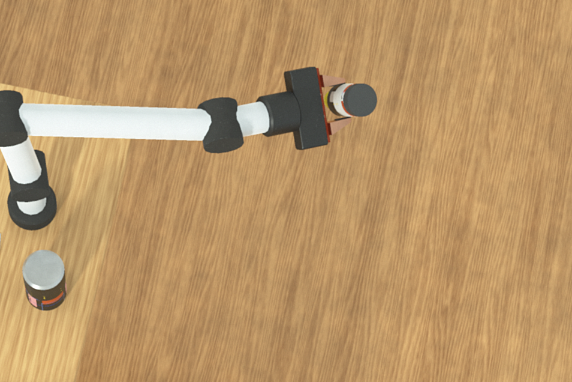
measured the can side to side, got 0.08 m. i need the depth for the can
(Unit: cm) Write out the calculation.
True size = 8.0 cm, as given
Opposite edges: (24, 283), (65, 277)
Size in the image = √((65 − 24)² + (283 − 277)²) = 41 px
Focal length ≈ 2310 px
Distance from the camera = focal length × true size ÷ size in the image = 2310 × 8.0 ÷ 41 = 450.7 cm
